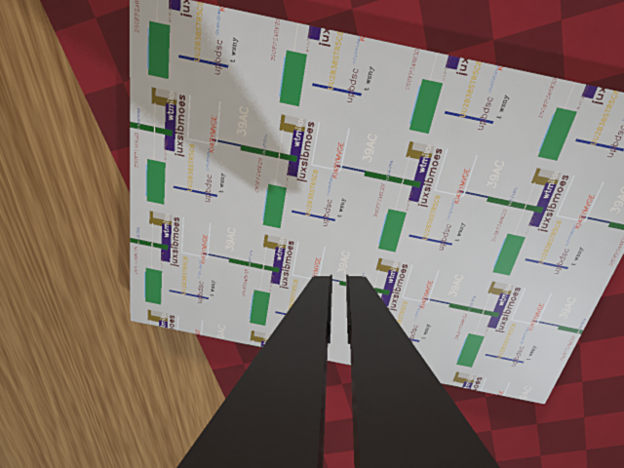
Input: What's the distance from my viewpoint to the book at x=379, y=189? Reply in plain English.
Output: The depth is 16.1 centimeters.
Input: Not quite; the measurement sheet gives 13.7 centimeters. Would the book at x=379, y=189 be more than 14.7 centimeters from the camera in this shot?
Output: No.
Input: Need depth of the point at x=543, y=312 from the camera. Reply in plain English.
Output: That's 14.7 centimeters.
